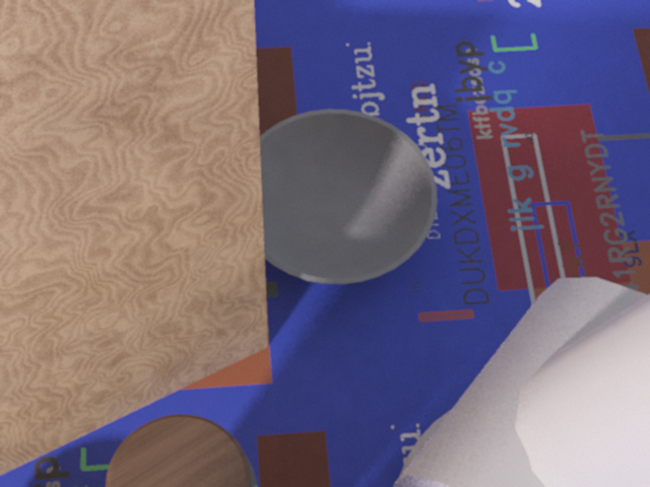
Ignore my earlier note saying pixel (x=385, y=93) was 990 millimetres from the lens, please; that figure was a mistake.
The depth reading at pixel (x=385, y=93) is 763 millimetres.
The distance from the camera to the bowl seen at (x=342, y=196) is 721 millimetres.
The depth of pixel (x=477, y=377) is 527 millimetres.
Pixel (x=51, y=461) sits 642 millimetres from the camera.
